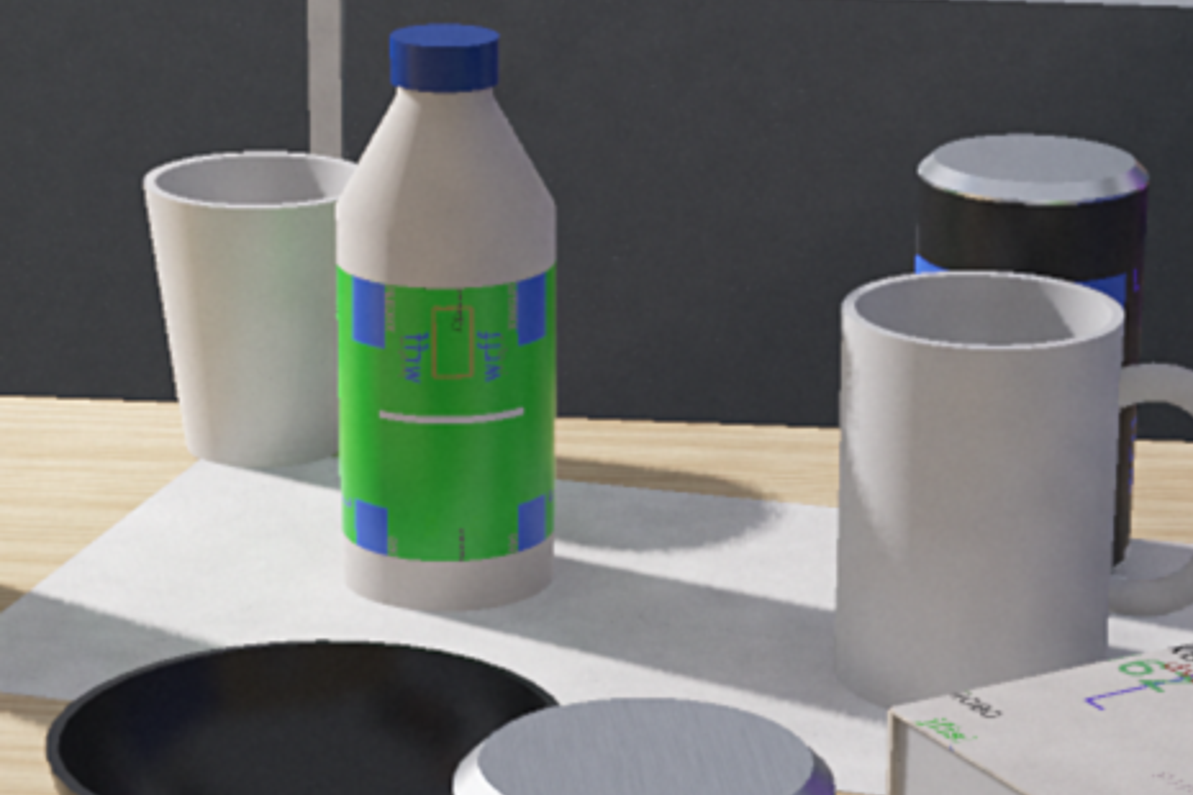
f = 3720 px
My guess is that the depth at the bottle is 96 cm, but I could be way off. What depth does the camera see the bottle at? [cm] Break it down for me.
Actual size ≈ 16.4 cm
Edge pixels: (445, 26), (445, 611)
Size in the image = 611 − 26 = 585 px
Distance from the camera = focal length × actual size ÷ size in the image = 3720 × 16.4 ÷ 585 = 104.3 cm
